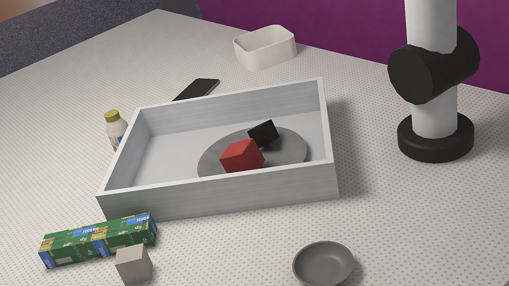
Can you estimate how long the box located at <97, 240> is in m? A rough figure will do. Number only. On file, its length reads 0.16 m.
0.16

